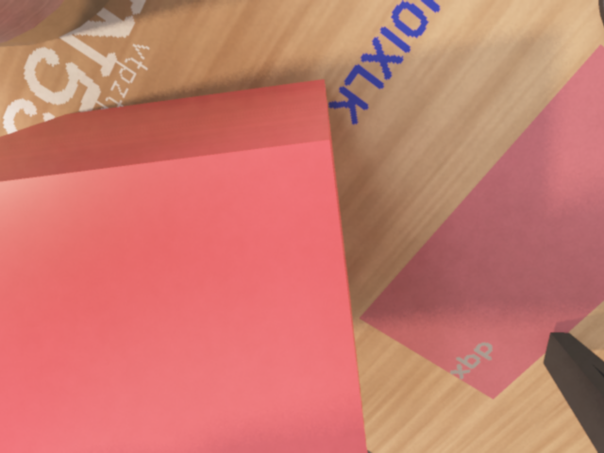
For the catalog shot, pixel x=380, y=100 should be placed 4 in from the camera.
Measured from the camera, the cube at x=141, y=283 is 1.9 in away.
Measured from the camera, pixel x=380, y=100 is 3.5 in away.
